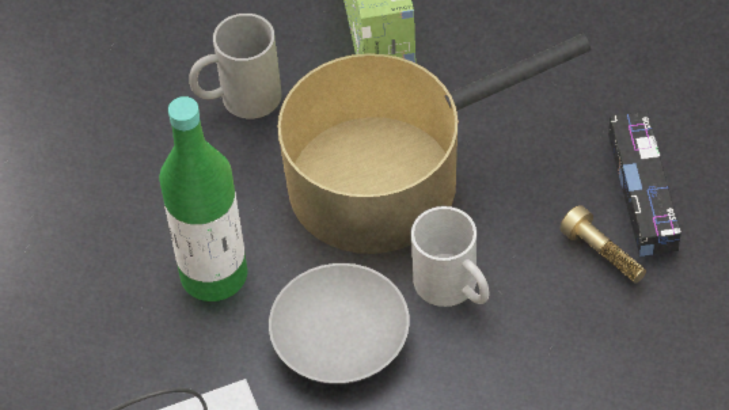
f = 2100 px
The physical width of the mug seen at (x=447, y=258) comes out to 7 cm.
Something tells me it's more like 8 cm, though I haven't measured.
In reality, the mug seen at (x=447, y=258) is 7 cm wide.
